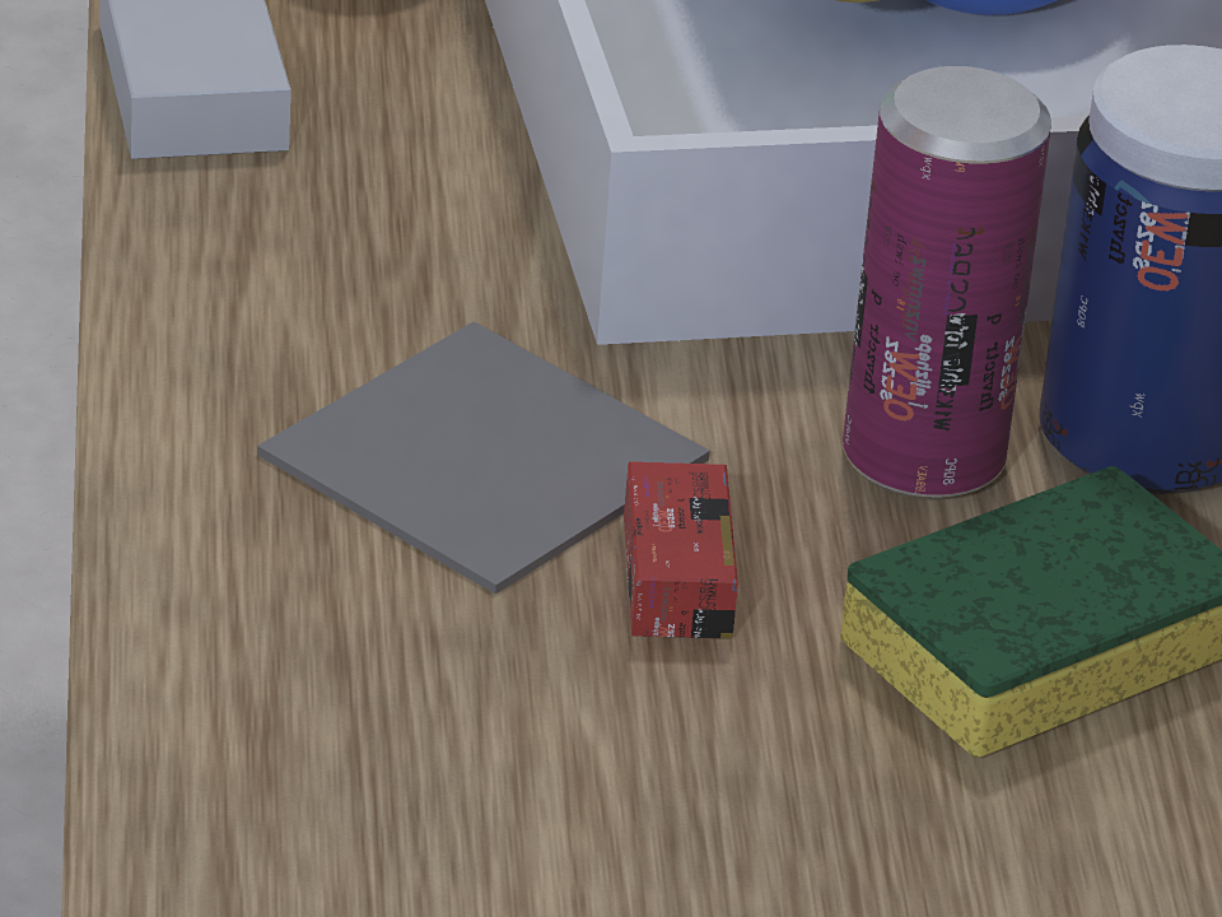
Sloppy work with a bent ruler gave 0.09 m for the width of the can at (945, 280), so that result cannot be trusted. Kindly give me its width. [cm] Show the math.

Distance from the camera ~ 153.4 cm
Edges: (862, 272), (1028, 293)
Apparent span = sqrt((1028 - 862)**2 + (293 - 272)**2) = 167 px
Focal length ~ 4920 px
Actual span = distance from the camera * apparent span / focal length = 153.4 * 167 / 4920 = 5.2 cm
